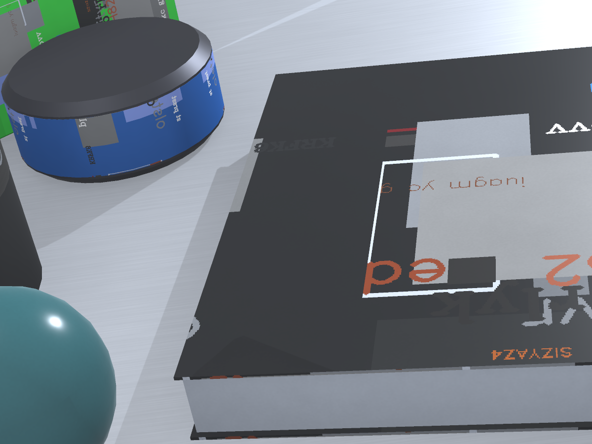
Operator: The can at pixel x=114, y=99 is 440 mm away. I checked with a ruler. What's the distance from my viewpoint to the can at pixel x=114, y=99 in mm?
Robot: 440 mm
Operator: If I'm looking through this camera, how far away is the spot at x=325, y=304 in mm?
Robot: about 331 mm
